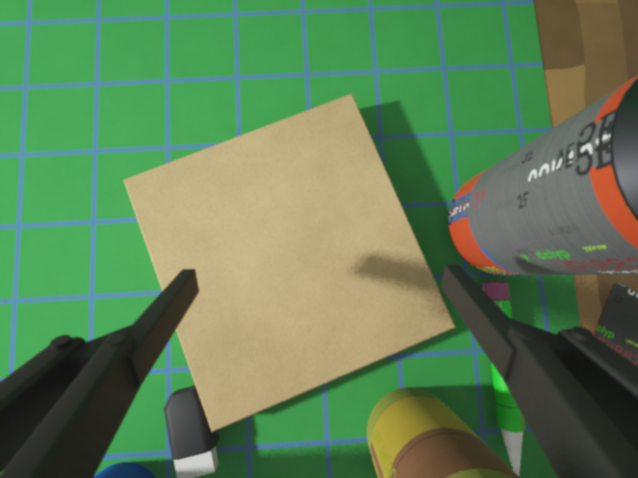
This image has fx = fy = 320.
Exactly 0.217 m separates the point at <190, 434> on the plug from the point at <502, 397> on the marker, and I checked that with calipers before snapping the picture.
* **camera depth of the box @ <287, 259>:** 0.226 m
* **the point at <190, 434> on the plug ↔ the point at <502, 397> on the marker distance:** 0.217 m
